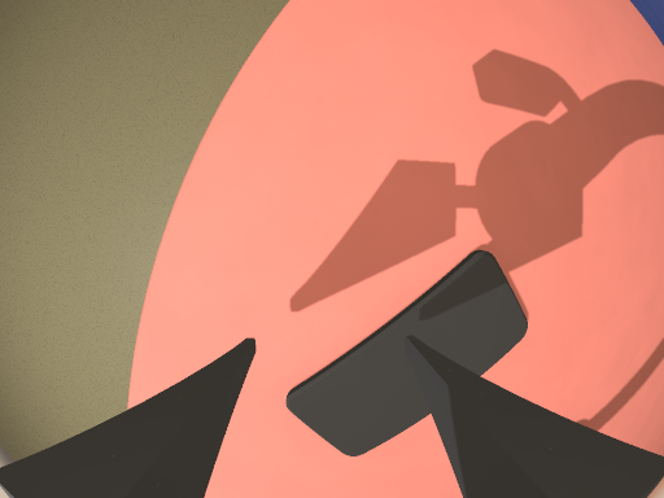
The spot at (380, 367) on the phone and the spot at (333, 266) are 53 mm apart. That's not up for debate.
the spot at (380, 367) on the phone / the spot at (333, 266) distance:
53 mm
